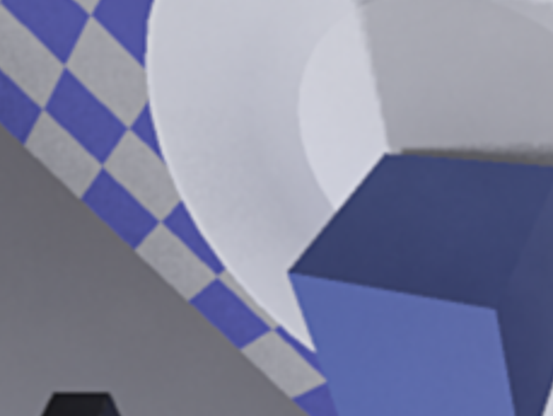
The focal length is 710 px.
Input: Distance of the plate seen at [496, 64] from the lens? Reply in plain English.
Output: The camera is 17.3 centimetres from the plate seen at [496, 64].
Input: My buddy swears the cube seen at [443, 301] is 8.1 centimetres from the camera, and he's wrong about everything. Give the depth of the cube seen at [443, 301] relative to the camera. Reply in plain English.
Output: Looks like 15.2 centimetres.
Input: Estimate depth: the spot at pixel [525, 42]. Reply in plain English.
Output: Looks like 16.4 centimetres.
